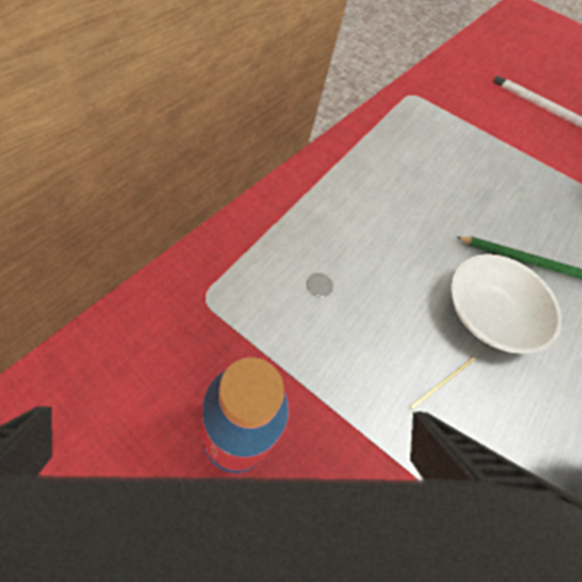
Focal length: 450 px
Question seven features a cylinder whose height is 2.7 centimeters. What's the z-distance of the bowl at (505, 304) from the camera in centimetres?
39.5 centimeters
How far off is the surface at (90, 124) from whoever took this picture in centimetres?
56.1 centimeters
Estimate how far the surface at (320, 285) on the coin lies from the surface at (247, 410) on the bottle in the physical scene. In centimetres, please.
18.3 centimeters
